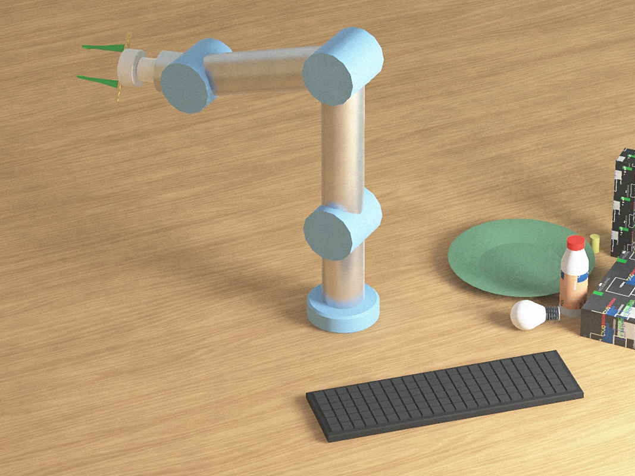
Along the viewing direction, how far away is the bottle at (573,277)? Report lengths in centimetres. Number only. 482
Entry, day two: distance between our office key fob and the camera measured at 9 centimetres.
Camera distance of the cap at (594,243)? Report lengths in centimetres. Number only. 503
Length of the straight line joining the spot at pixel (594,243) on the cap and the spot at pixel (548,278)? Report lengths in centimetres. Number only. 12
